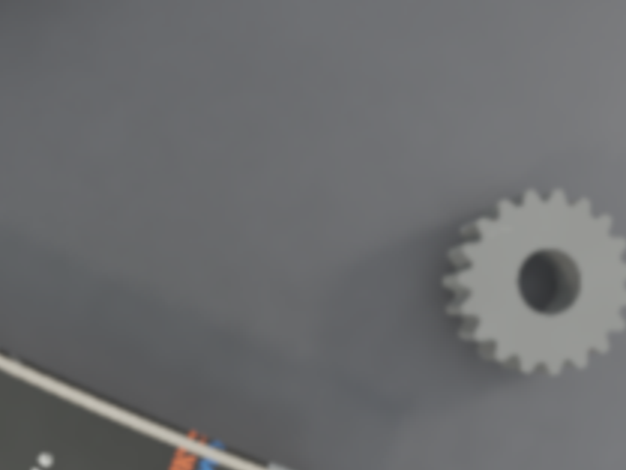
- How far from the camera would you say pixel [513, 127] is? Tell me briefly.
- Somewhere near 18 centimeters.
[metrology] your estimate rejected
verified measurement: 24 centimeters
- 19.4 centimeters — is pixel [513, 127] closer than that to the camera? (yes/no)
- No
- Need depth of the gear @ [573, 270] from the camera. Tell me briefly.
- 22.1 centimeters from the camera.
